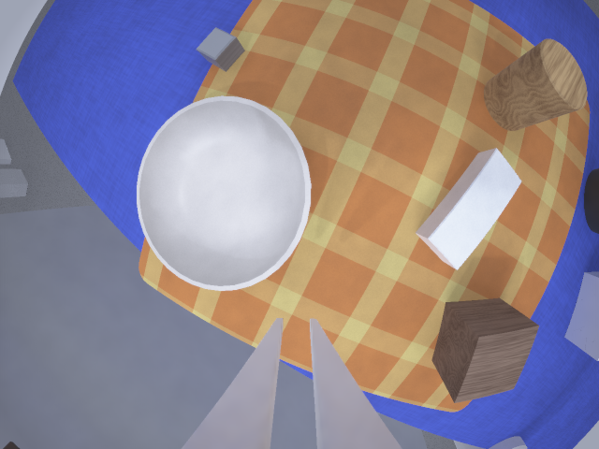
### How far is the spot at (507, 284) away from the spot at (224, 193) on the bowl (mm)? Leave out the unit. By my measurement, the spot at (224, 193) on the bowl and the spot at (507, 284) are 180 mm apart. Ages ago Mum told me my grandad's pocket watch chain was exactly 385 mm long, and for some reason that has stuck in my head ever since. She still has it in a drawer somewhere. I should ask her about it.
180

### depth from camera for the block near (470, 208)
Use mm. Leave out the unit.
101

